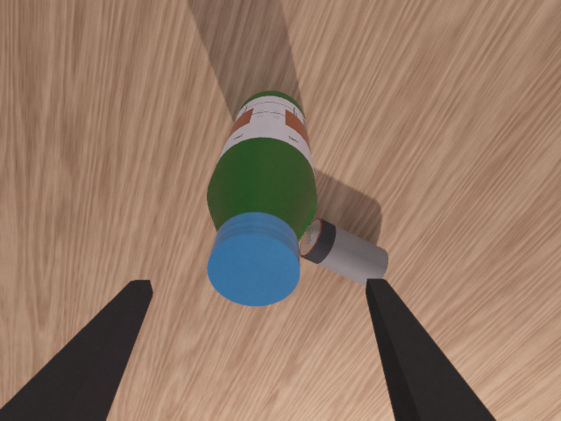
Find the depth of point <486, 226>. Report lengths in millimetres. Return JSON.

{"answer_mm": 284}

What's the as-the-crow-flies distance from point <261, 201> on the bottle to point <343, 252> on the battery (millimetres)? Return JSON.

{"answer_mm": 149}

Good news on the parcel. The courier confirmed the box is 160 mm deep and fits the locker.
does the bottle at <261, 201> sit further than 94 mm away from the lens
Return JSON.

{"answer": true}

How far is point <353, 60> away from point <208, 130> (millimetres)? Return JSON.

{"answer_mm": 106}

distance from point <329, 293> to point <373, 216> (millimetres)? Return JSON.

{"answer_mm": 87}

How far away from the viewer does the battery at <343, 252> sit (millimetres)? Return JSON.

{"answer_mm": 261}

